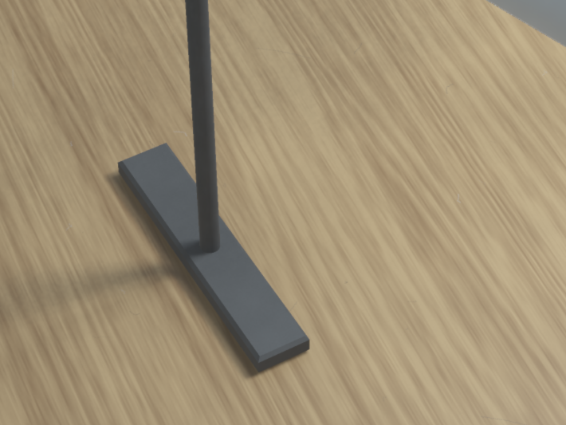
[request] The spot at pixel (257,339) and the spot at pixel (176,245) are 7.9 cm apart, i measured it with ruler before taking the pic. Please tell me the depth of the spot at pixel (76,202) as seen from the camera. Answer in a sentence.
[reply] The range from the camera to the spot at pixel (76,202) is 121.8 cm.
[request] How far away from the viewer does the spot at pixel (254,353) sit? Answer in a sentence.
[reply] The depth at the spot at pixel (254,353) is 113.3 cm.
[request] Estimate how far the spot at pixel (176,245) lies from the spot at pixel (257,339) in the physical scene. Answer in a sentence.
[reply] Taking depth into account, the spot at pixel (257,339) and the spot at pixel (176,245) are 7.9 cm apart.
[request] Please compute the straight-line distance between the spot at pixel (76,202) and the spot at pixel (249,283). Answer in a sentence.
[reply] As the crow flies, the spot at pixel (76,202) to the spot at pixel (249,283) is 11.9 cm.
